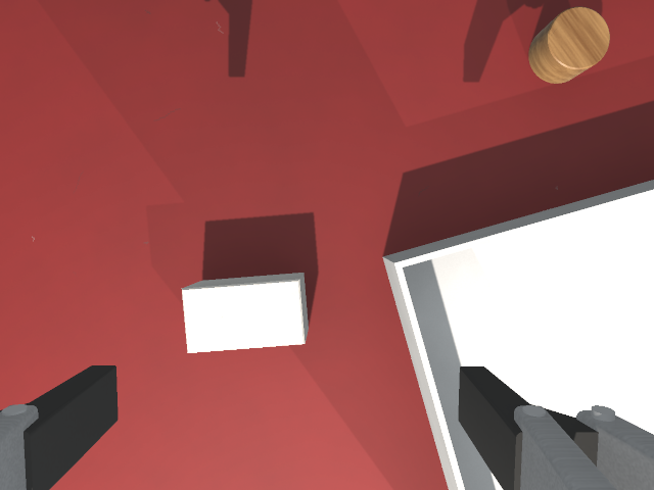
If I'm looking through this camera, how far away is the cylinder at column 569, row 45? 9in
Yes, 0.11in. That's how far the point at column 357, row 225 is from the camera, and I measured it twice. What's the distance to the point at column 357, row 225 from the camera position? It looks closer to 10in, so I'd double-check that 0.11in.
